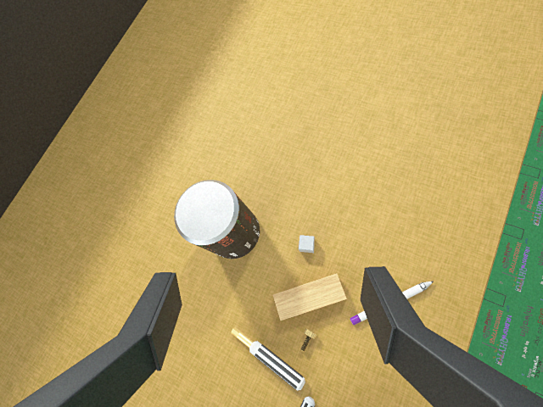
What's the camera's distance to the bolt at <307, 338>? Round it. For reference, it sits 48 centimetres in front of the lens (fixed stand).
48 centimetres
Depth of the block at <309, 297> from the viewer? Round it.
49 centimetres
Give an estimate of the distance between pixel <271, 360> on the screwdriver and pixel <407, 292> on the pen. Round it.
23 centimetres
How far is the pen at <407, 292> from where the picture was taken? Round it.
47 centimetres
